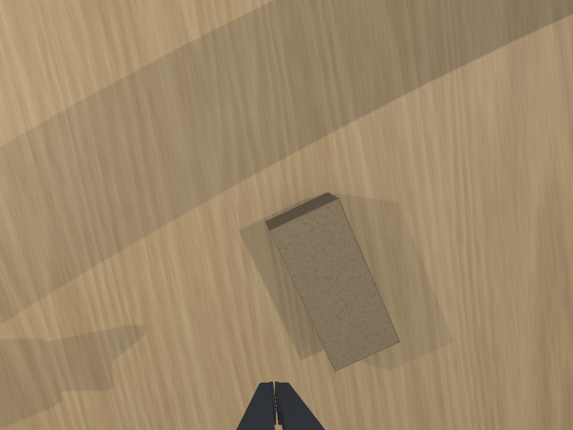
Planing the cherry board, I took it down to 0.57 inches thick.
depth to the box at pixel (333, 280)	10 inches.
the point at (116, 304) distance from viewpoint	10 inches.
